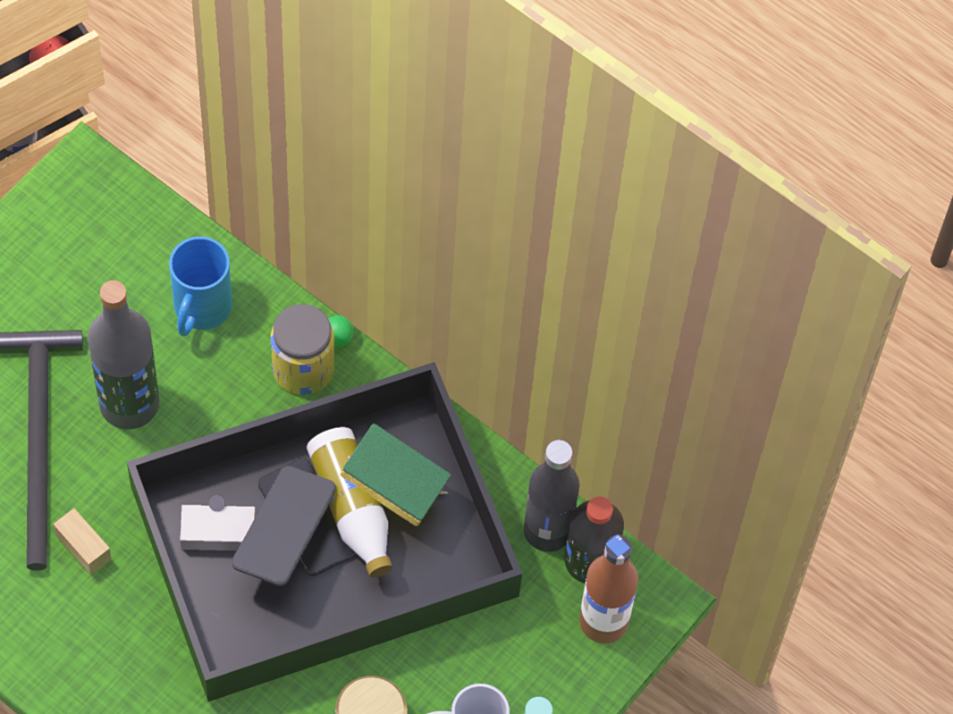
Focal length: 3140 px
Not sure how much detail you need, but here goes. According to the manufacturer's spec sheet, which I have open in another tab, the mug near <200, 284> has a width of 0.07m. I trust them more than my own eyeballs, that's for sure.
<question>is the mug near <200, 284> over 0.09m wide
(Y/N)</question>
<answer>N</answer>
